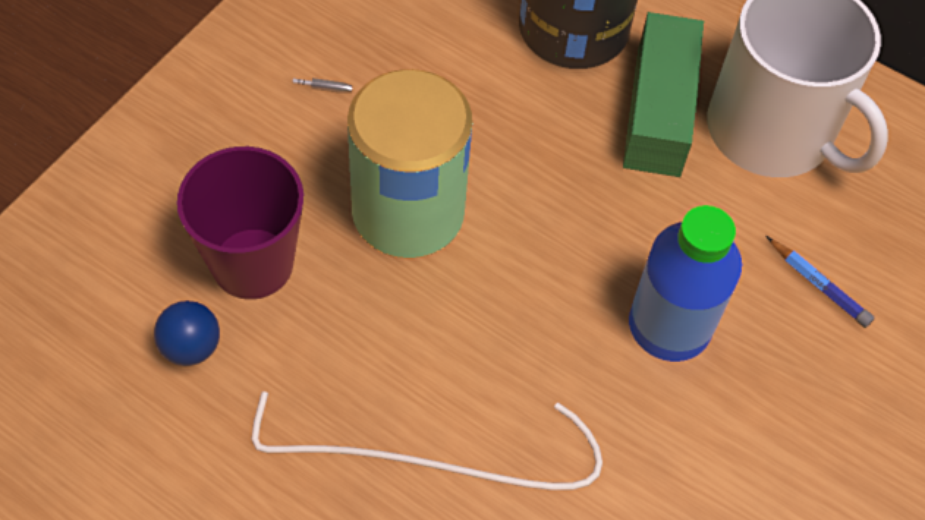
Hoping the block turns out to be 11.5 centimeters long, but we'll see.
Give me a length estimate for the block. 11.1 centimeters
